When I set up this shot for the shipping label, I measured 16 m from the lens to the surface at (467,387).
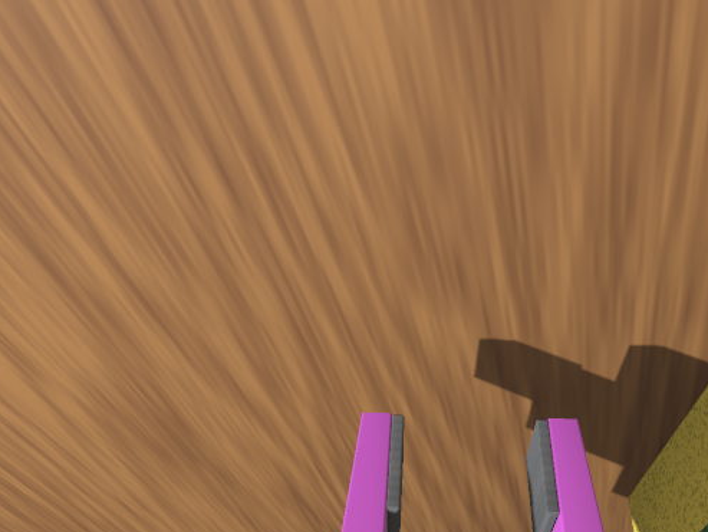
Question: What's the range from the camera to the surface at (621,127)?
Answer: 10.1 cm

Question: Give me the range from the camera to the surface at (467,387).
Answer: Roughly 15.7 cm. The 16 m figure must have the wrong number or unit.

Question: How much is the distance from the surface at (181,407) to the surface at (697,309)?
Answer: 12.5 cm

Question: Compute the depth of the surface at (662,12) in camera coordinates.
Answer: 8.8 cm

